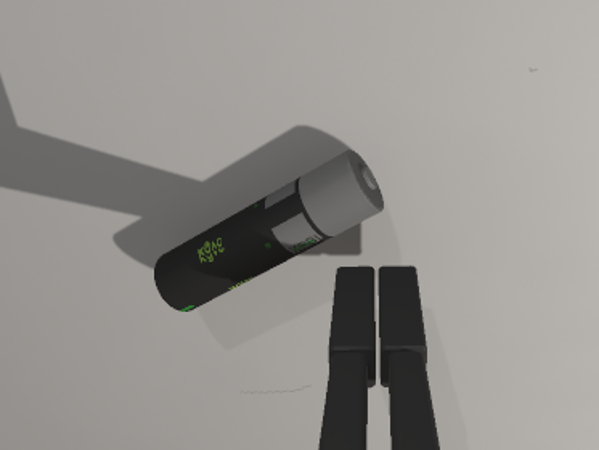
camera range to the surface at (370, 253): 15cm.
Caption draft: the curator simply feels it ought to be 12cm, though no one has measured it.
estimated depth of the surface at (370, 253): 15cm.
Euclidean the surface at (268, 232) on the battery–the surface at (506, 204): 7cm.
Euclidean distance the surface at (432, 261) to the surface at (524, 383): 6cm.
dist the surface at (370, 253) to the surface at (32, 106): 10cm.
